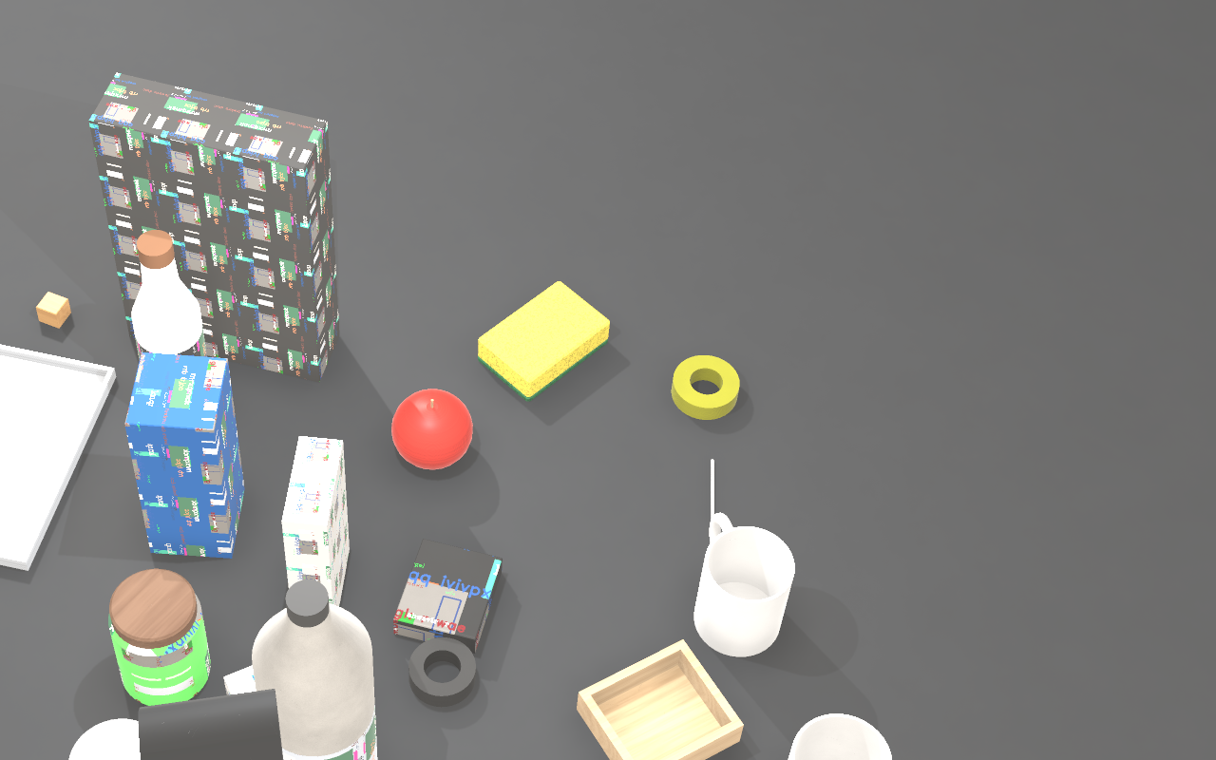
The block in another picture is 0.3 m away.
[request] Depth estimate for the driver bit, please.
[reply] about 1.88 m
